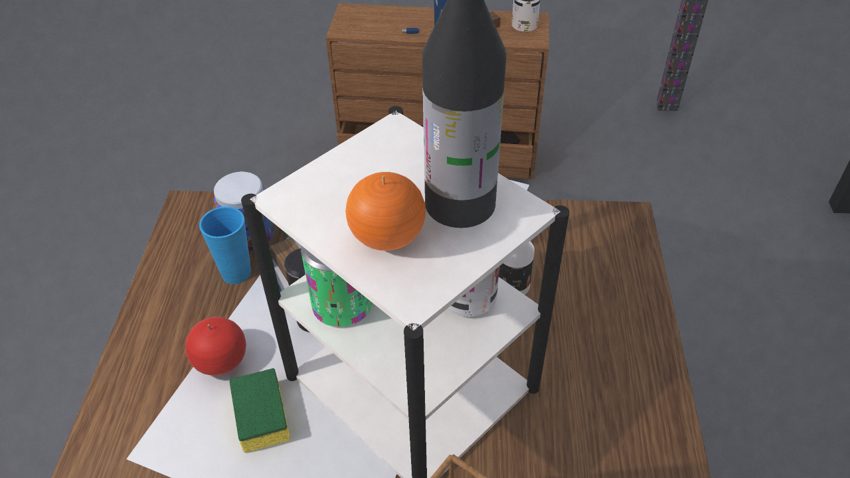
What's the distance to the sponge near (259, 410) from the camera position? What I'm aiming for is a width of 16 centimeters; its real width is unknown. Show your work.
Physical span ≈ 6.3 cm
Opposite edges: (235, 415), (283, 405)
Span in pixels = √((283 − 235)² + (415 − 405)²) = 49 px
Focal length ≈ 770 px
Distance = focal length × physical span ÷ span in pixels = 770 × 6.3 ÷ 49 = 99.0 cm
